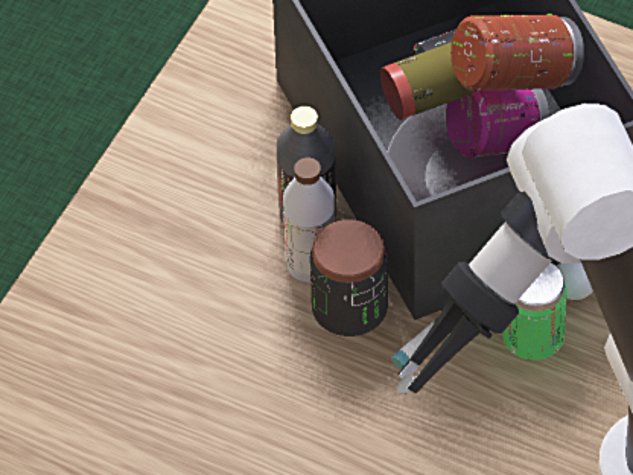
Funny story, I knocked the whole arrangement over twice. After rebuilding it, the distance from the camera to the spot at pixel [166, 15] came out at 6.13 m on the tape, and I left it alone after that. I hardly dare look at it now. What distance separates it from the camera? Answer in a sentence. Seen from the camera, the spot at pixel [166, 15] lies at a depth of 6.13 m.
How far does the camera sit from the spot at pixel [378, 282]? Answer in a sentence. Measured from the camera, the spot at pixel [378, 282] is 4.68 m away.
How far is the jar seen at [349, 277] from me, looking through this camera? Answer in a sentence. Measured from the camera, the jar seen at [349, 277] is 4.65 m away.
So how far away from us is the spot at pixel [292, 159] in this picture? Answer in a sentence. The scene depth at the spot at pixel [292, 159] is 4.73 m.
